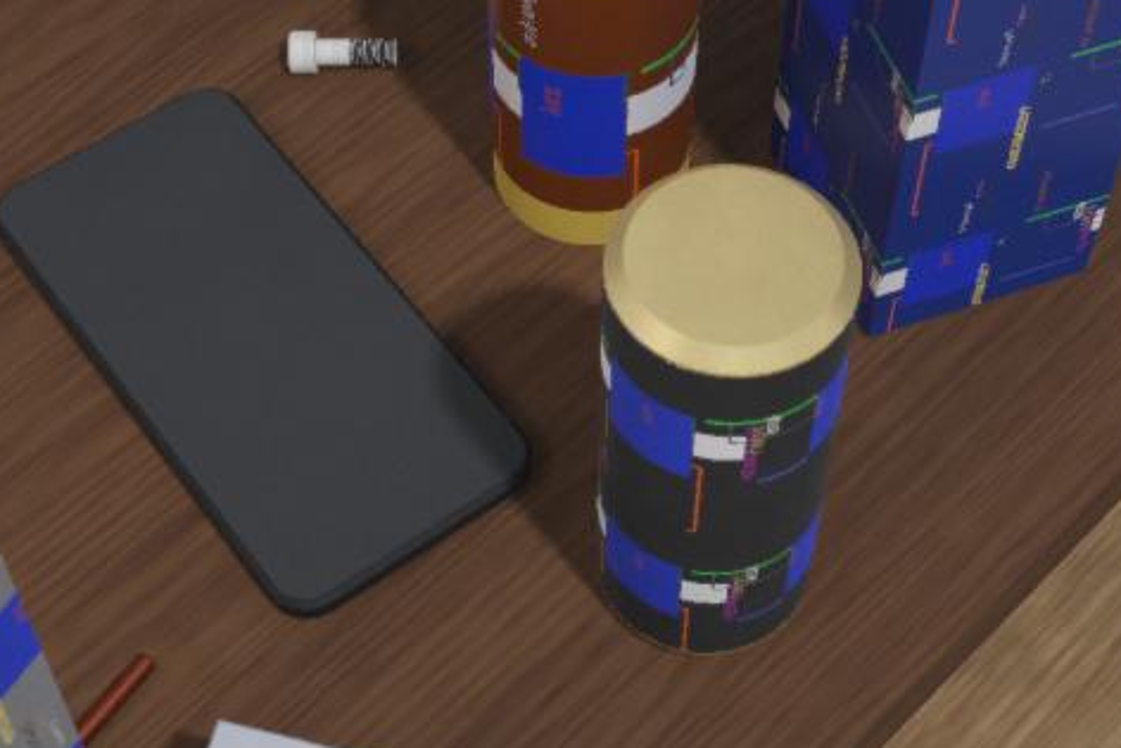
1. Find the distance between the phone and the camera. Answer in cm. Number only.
60.3
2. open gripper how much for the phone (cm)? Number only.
7.8
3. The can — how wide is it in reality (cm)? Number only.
5
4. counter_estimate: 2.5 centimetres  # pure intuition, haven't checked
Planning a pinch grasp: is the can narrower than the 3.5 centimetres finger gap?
No
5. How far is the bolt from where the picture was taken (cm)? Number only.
66
